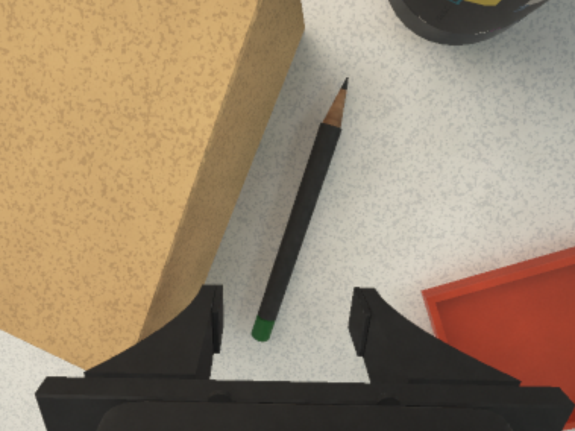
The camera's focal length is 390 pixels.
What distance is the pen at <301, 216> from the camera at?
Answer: roughly 179 mm
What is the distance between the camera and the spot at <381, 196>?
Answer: roughly 185 mm
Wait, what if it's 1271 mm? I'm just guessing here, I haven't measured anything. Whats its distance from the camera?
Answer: roughly 185 mm
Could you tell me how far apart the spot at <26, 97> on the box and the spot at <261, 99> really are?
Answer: roughly 76 mm
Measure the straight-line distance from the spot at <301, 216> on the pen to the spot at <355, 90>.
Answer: roughly 58 mm
